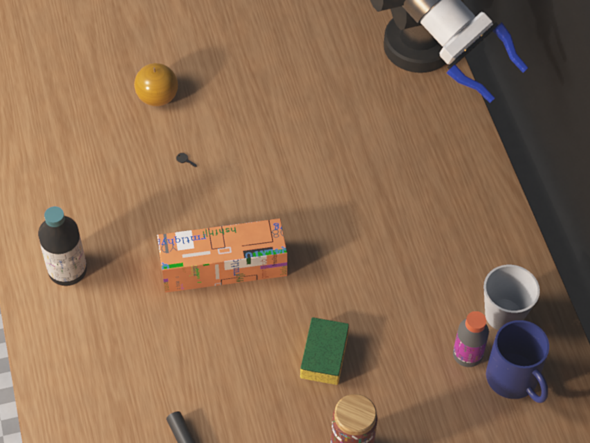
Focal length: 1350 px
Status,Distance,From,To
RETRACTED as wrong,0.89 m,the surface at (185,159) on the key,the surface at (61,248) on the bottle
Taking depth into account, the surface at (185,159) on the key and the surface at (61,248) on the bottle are 0.33 m apart.
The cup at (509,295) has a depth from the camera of 2.18 m.
